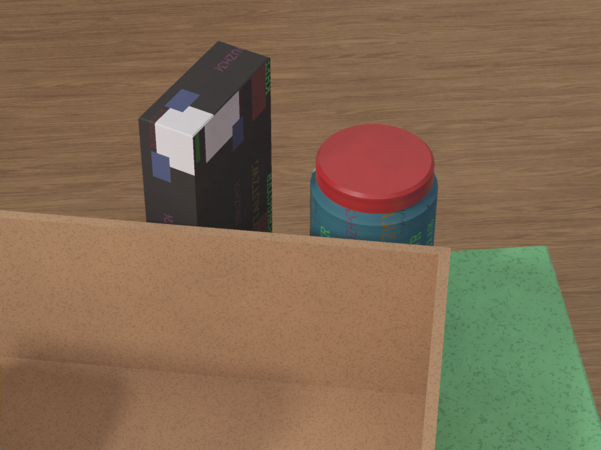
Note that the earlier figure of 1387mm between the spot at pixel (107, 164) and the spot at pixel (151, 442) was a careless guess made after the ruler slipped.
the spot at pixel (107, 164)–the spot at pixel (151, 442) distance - 1206mm.
